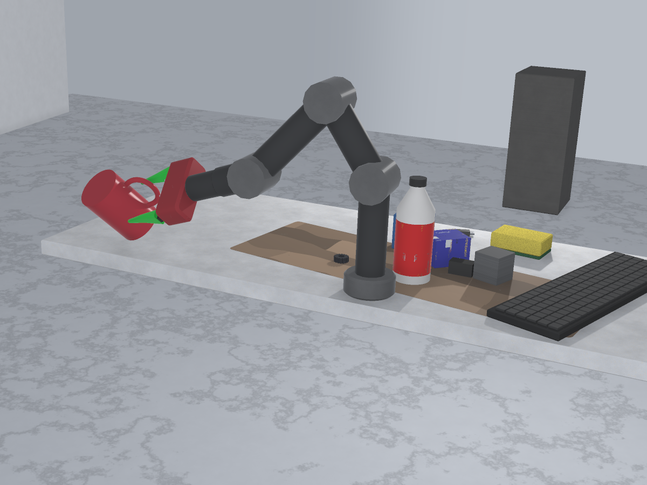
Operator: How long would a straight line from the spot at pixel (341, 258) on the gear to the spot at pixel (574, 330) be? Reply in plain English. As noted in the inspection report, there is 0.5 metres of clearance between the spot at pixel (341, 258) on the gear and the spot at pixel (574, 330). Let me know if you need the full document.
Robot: I get 0.5 metres.
